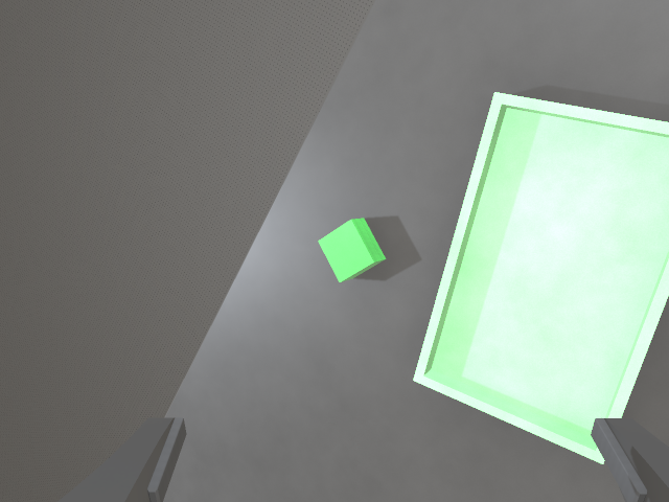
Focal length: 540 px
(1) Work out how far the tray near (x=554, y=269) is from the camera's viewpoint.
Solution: approximately 14.8 inches
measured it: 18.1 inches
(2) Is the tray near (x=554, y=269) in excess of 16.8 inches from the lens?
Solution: yes
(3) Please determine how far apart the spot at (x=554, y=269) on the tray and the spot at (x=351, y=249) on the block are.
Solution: approximately 7.2 inches
